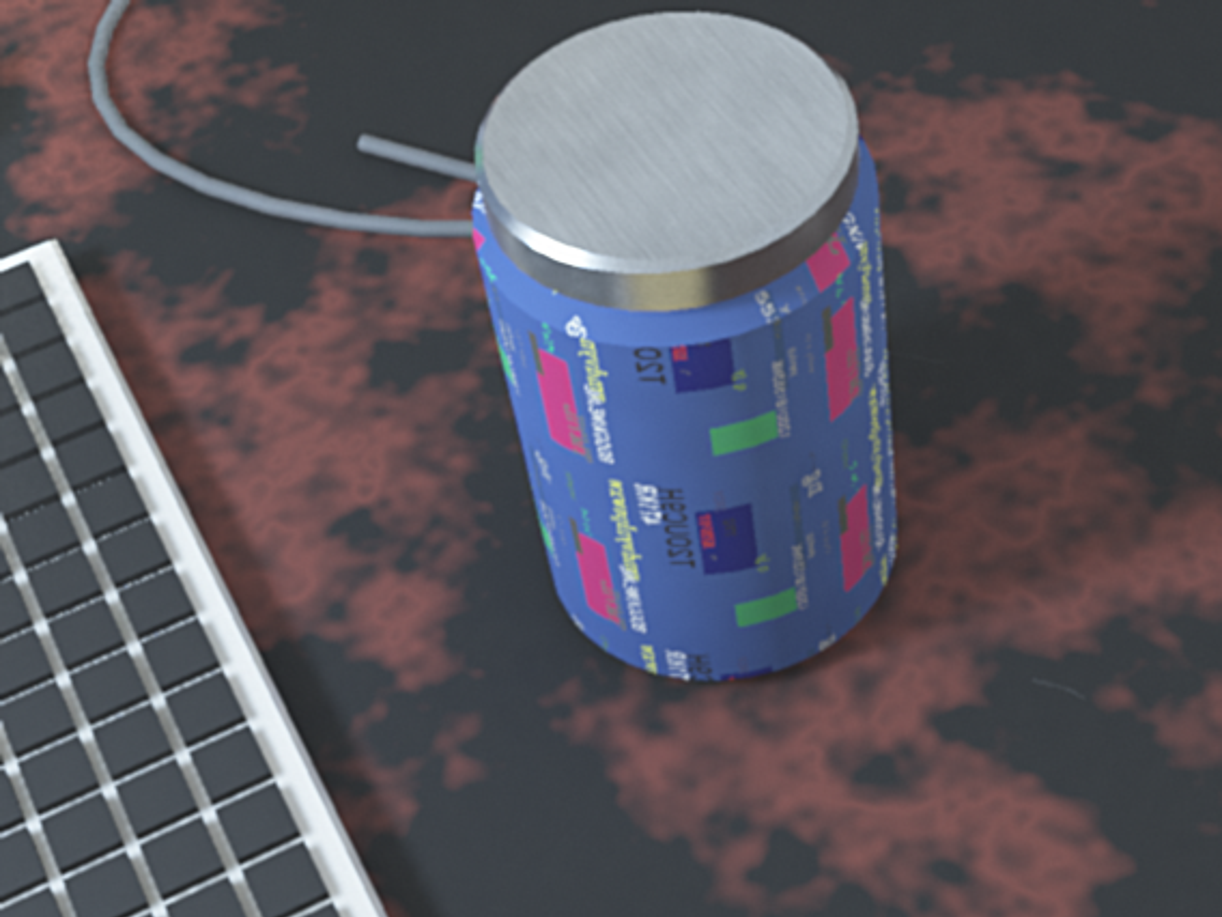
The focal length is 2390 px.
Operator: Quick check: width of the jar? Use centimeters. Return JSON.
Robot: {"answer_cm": 8.6}
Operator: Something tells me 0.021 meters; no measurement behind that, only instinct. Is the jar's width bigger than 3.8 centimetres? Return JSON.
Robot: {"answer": true}
